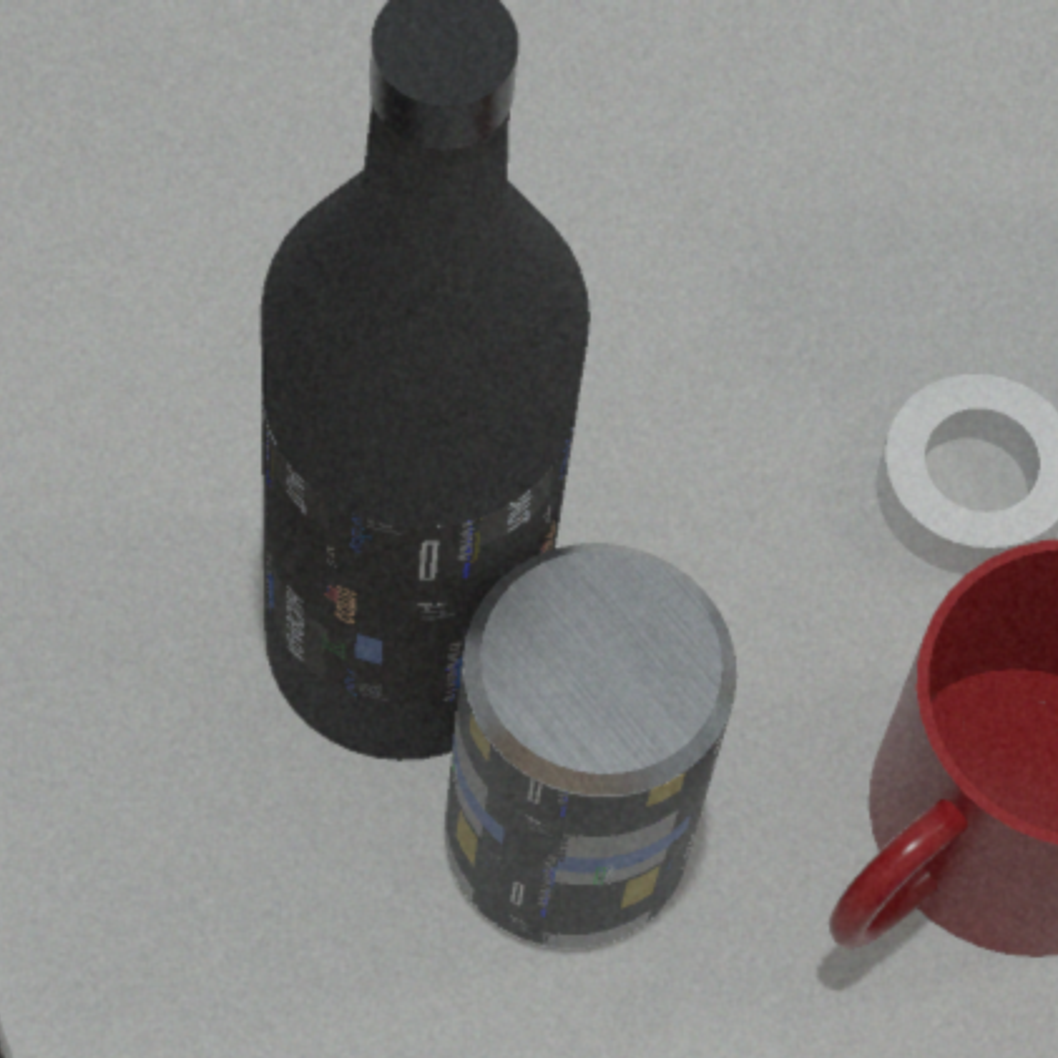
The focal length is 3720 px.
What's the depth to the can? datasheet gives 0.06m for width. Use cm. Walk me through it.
Physical size = 6.0 cm (as stated)
Edges: (459, 709), (710, 781)
Size in the image = sqrt((710 - 459)^2 + (781 - 709)^2) = 261 px
Distance = focal length * physical size / size in the image = 3720 * 6.0 / 261 = 85.5 cm
